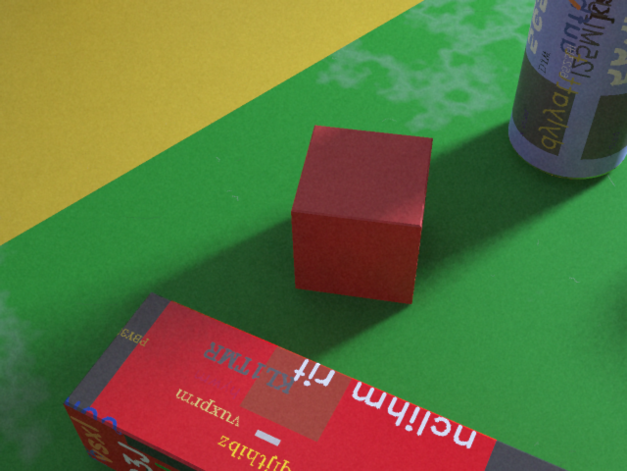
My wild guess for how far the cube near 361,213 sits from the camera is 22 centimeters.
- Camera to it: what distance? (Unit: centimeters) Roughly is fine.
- 29 centimeters
